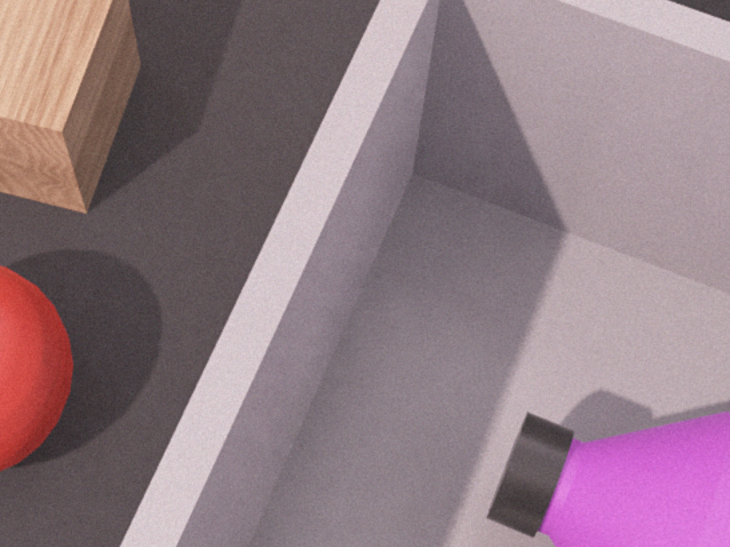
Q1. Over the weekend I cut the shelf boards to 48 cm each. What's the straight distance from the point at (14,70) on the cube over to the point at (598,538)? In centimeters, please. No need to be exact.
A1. 20

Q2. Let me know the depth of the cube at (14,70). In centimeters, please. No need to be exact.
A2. 42

